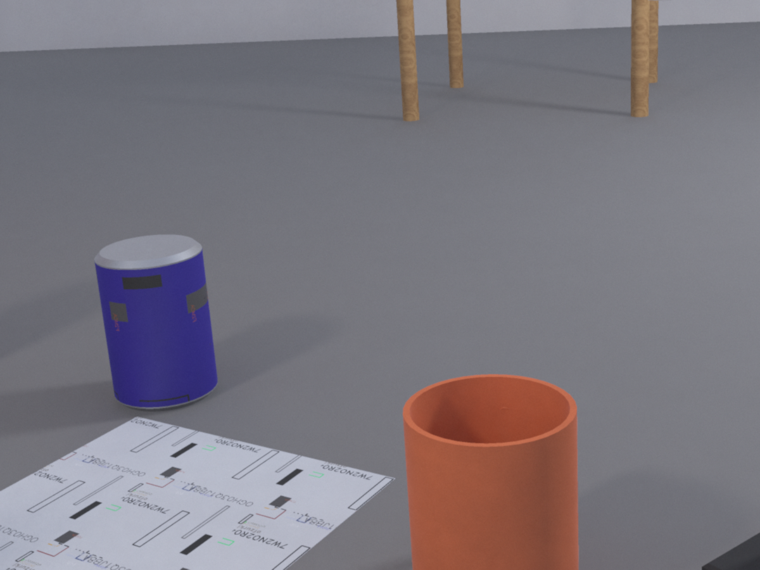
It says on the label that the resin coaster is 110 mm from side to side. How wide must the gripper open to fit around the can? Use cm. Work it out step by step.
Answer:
Depth ≈ 76.5 cm
Endpoints: (105, 330), (210, 315)
Span in pixels = √((210 − 105)² + (330 − 315)²) = 106 px
Focal length ≈ 1100 px
True span = depth × span in pixels ÷ focal length = 76.5 × 106 ÷ 1100 = 7.4 cm
